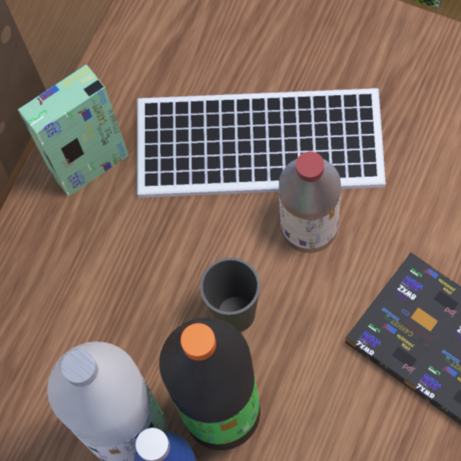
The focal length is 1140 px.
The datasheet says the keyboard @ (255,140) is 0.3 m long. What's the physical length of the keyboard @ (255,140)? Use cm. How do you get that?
Real size = 30.0 cm (from the question)
So the length is 30.0 cm.
